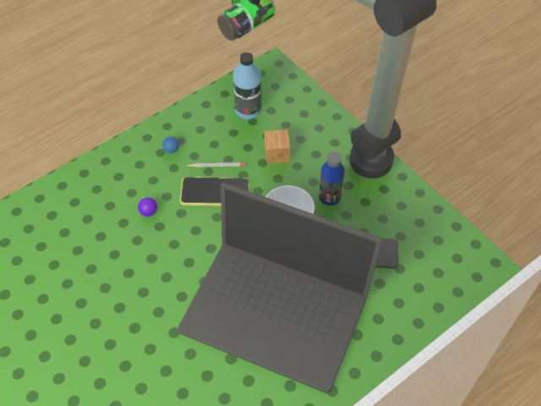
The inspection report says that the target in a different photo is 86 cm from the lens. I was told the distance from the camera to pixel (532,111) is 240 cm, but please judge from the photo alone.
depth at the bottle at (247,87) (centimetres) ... 169
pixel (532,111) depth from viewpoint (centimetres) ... 301
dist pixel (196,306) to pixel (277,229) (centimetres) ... 23
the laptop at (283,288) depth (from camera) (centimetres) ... 151
